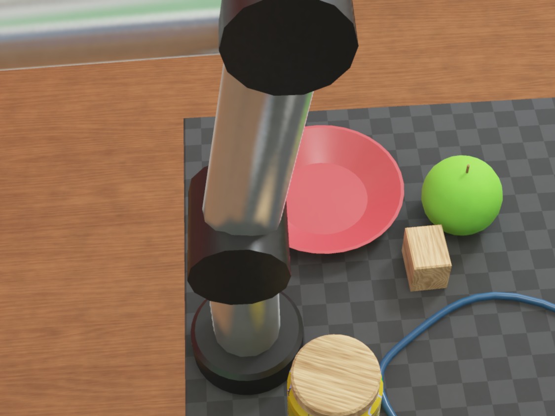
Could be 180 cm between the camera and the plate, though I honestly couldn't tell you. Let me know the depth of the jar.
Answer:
71.9 cm
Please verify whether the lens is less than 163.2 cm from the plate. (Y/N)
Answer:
Y
